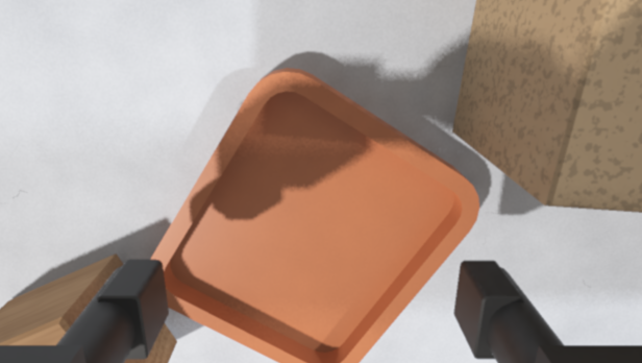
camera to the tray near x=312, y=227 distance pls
15.8 cm
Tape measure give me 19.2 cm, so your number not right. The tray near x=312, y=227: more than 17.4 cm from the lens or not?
yes
